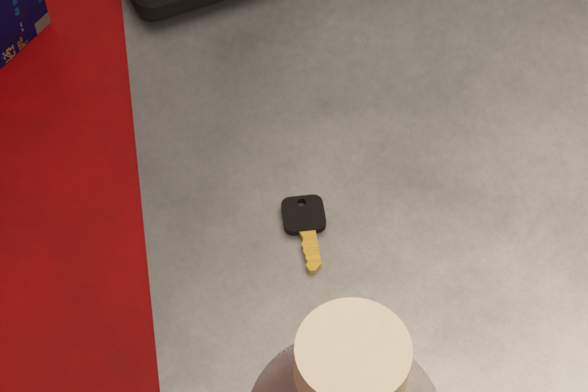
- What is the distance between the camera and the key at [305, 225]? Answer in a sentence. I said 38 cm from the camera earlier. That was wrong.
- The camera is separated from the key at [305, 225] by 46.2 cm.
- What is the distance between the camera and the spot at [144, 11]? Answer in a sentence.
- Measured from the camera, the spot at [144, 11] is 52.8 cm away.
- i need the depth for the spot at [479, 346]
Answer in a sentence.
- The distance from the camera to the spot at [479, 346] is 43.3 cm.
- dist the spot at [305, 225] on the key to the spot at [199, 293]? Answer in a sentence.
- The spot at [305, 225] on the key and the spot at [199, 293] are 5.4 cm apart.
